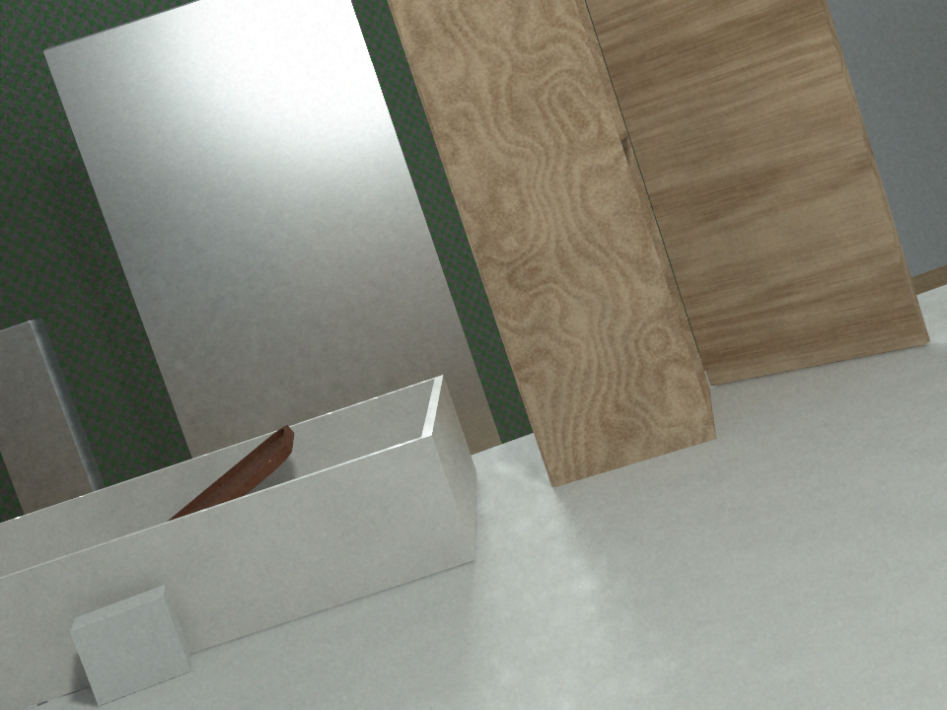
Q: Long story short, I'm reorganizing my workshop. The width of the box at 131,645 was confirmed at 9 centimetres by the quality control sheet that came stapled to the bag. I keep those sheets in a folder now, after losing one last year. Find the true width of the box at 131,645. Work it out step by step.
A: Physical size = 9.0 cm (as stated)
So the width is 9.0 cm.
